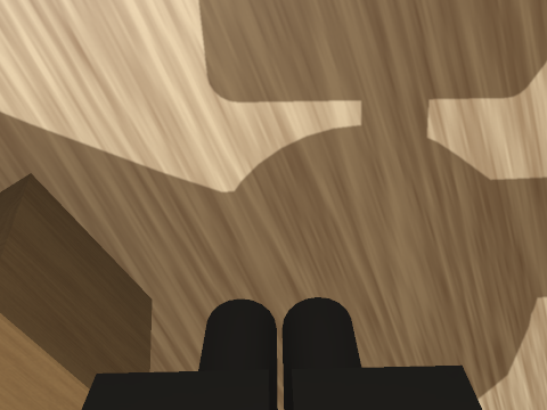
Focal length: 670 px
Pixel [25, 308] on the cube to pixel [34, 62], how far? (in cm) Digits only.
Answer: 6
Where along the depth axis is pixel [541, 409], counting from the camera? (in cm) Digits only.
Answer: 26
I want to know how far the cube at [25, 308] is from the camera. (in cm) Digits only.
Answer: 14
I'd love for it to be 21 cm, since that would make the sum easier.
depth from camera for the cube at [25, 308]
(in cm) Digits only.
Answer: 14
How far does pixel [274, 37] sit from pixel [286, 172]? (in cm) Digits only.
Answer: 4
